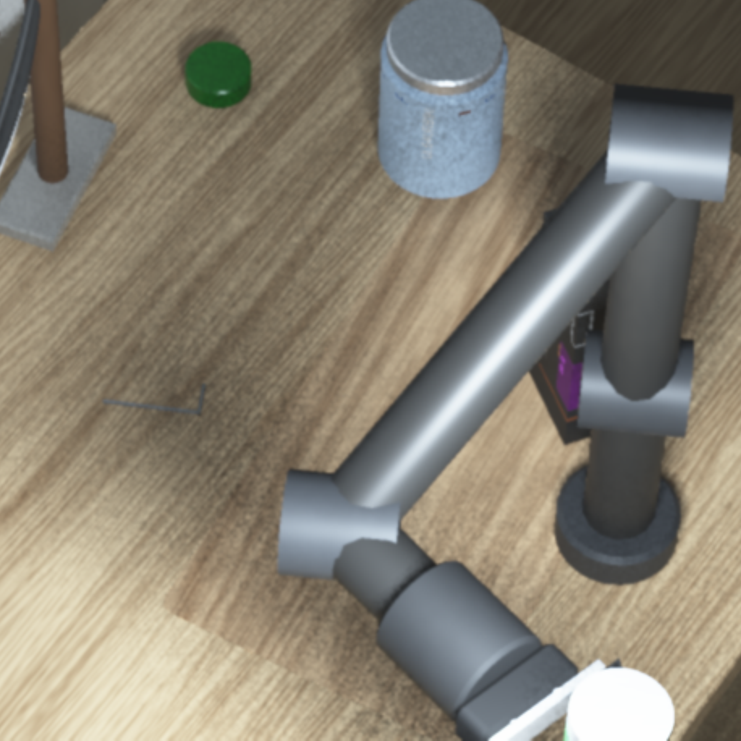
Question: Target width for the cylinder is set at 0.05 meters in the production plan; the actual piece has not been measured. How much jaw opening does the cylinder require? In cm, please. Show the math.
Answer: Depth ≈ 302.8 cm
Edges: (185, 74), (251, 74)
Size in the image = 251 - 185 = 66 px
Focal length ≈ 4100 px
True size = depth * size in the image / focal length = 302.8 * 66 / 4100 = 4.9 cm
